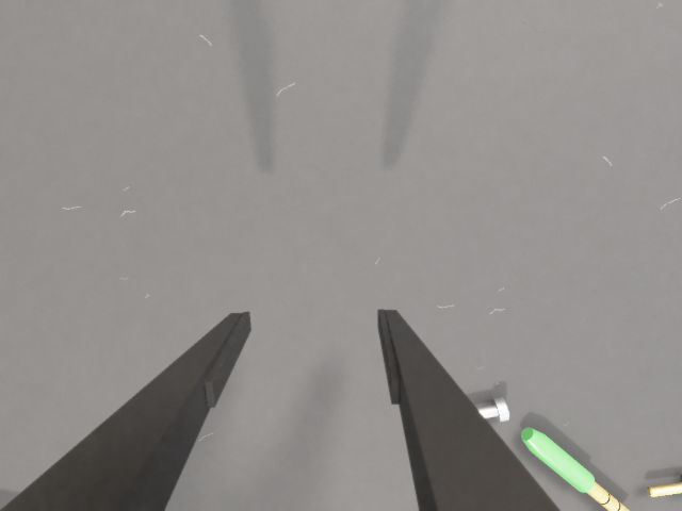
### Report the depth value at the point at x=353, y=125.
The camera is 15.3 centimeters from the point at x=353, y=125.

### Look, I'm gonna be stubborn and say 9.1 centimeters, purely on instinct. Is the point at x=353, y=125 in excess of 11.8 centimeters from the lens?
Yes.

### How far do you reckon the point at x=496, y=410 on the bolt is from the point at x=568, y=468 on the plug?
It comes to 4.3 centimeters.

